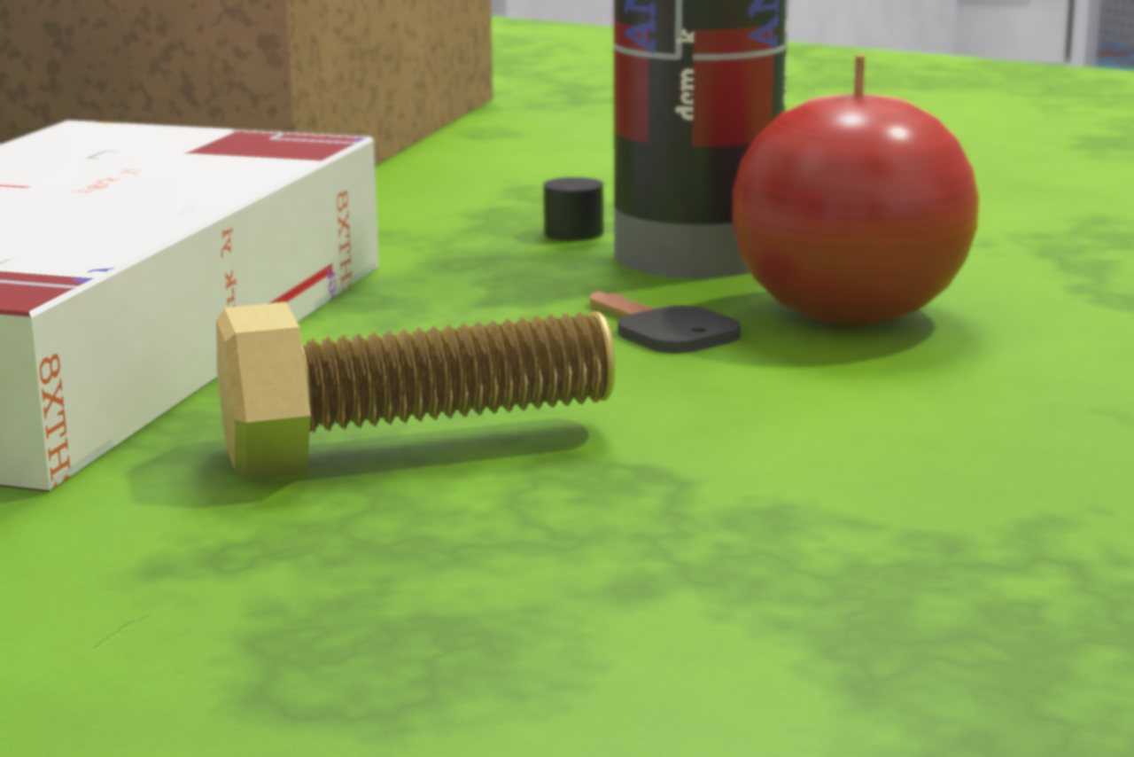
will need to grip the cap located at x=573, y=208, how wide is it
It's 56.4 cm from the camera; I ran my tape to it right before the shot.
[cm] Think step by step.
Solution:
Distance ≈ 56.4 cm (from the question)
Edges: (543, 208), (603, 208)
Span in pixels = 603 - 543 = 60 px
Focal length ≈ 1920 px
Real span = distance × span in pixels / focal length = 56.4 × 60 / 1920 = 1.8 cm
